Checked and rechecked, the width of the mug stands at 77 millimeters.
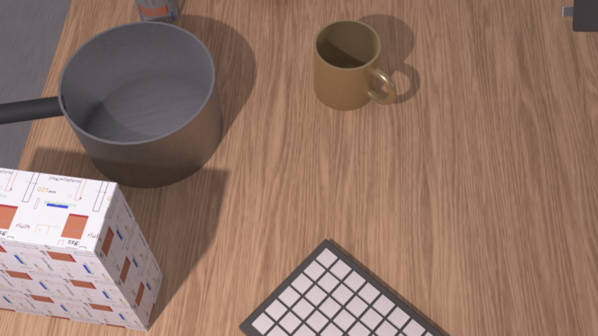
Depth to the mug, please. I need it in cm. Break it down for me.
Real span ≈ 7.7 cm (from the question)
Opposite edges: (313, 70), (378, 60)
Span in pixels = √((378 − 313)² + (70 − 60)²) = 66 px
Focal length ≈ 680 px
Distance = focal length × real span / span in pixels = 680 × 7.7 / 66 = 79.3 cm
